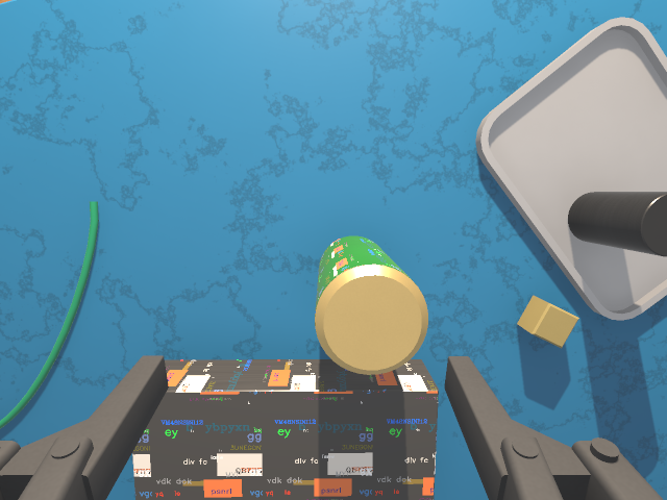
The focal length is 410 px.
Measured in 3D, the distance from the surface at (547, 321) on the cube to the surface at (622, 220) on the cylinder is 87 mm.
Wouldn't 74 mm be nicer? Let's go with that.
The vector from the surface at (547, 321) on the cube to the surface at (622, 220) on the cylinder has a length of 87 mm.
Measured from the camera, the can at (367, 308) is 187 mm away.
